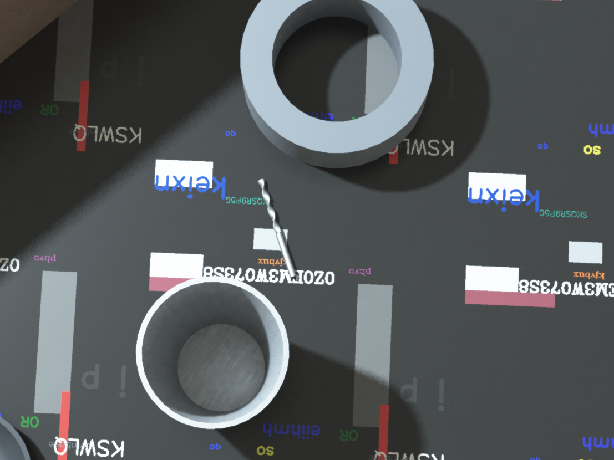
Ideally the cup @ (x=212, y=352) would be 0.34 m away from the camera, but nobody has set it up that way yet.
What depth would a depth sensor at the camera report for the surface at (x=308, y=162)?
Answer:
1.17 m
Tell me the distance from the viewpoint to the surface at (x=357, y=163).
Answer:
1.17 m
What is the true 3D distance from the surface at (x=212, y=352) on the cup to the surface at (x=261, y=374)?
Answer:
0.032 m
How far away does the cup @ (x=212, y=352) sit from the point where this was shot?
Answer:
1.155 m
